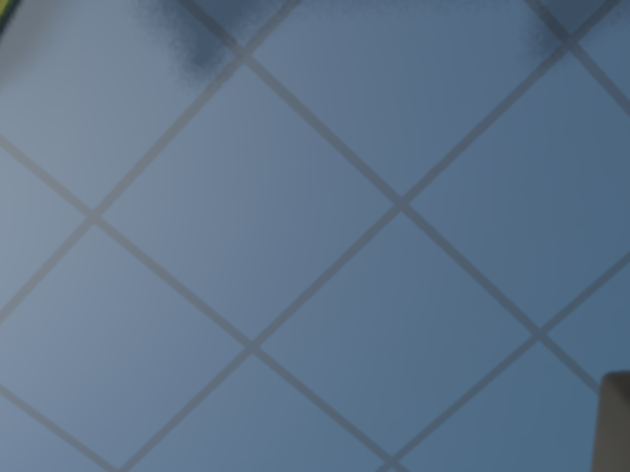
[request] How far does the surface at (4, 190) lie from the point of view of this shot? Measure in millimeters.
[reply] 216 mm
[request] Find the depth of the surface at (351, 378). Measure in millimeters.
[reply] 249 mm
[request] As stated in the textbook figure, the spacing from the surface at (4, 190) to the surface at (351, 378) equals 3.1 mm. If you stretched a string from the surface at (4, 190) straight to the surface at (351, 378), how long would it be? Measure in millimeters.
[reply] That 3.1 mm doesn't fit this picture. I'd estimate 113 mm.
